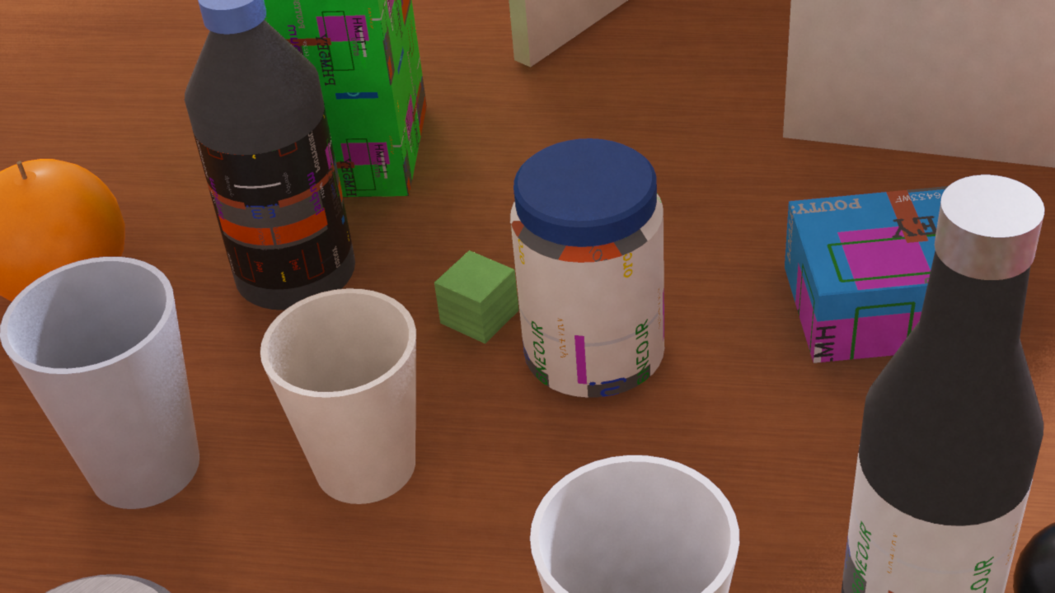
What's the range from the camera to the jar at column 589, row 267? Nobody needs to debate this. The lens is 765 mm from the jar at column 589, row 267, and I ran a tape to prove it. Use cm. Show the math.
Depth ≈ 76.5 cm (your figure)
So the depth is 76.5 cm.
